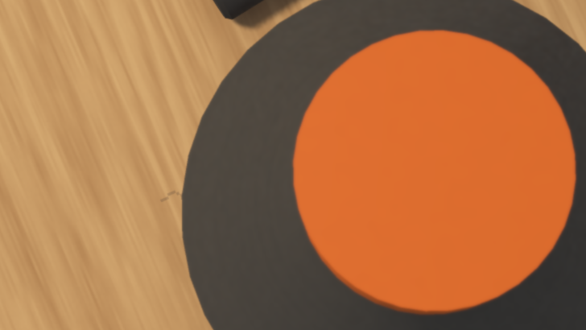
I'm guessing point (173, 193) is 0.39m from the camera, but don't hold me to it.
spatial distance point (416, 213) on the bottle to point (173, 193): 0.17m
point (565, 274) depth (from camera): 0.22m
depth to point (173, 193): 0.36m
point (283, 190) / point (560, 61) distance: 0.04m
